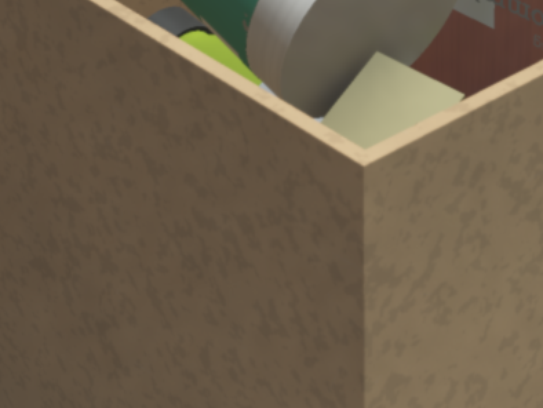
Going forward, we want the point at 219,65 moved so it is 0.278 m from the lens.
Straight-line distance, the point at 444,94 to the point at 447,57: 0.165 m.
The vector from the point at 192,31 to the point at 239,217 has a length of 0.183 m.
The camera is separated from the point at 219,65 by 0.365 m.
